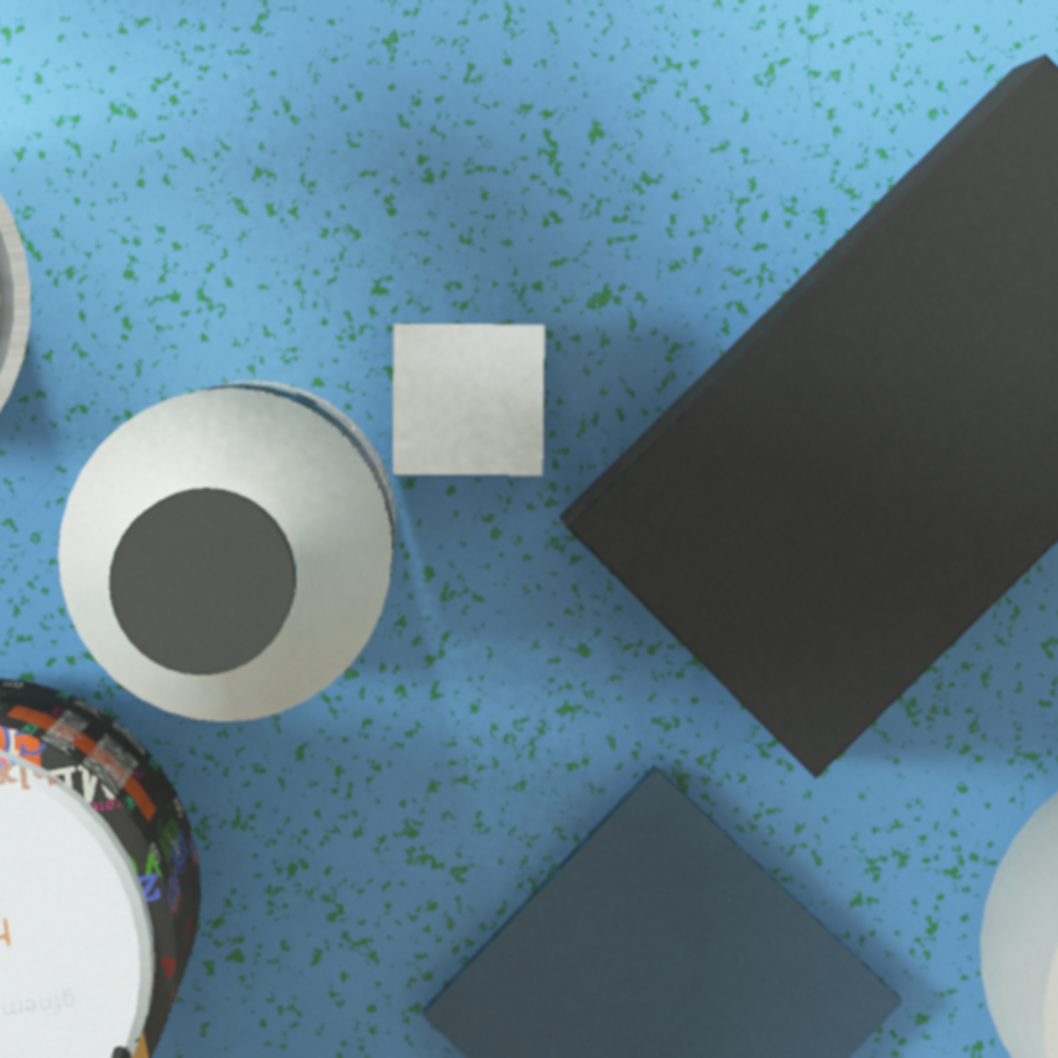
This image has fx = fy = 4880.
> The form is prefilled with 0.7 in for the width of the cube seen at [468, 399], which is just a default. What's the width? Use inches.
~1.2 in
